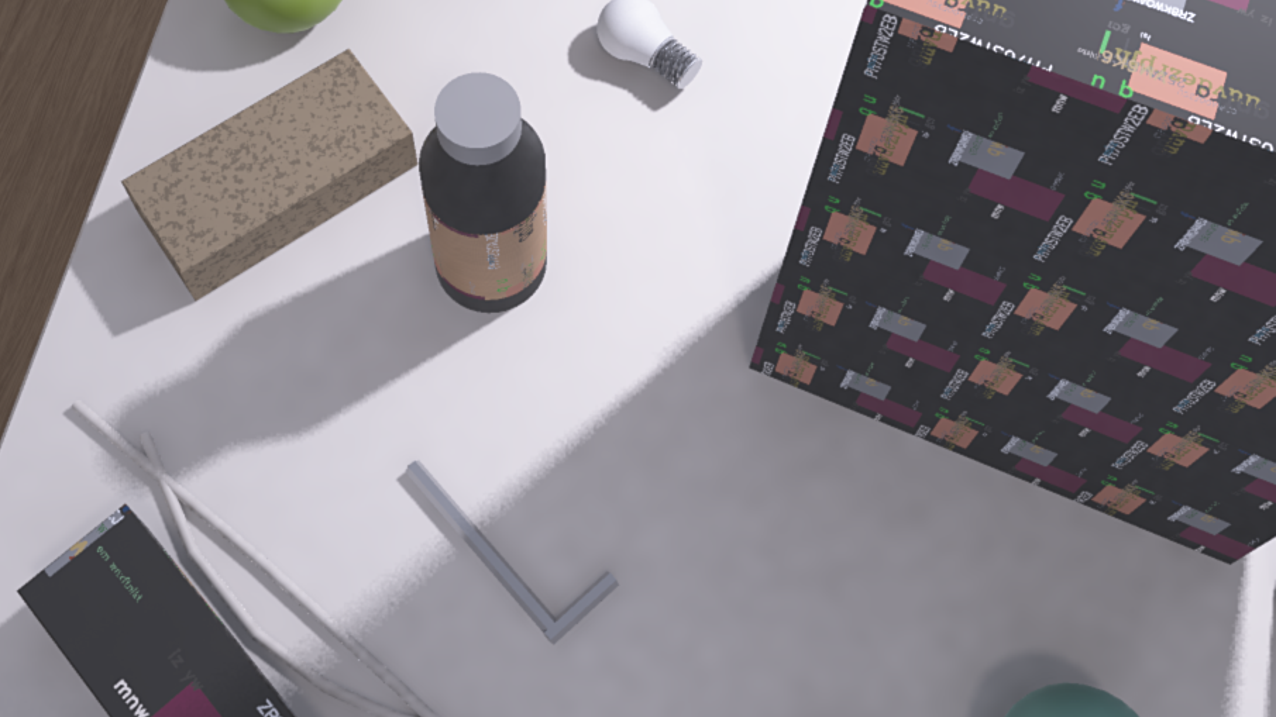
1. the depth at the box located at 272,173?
65.6 cm
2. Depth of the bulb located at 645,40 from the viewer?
69.7 cm
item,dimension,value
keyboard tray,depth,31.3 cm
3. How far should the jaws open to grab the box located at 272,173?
5.7 cm
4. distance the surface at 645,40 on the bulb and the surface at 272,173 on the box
16.9 cm
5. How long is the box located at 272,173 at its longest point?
11 cm
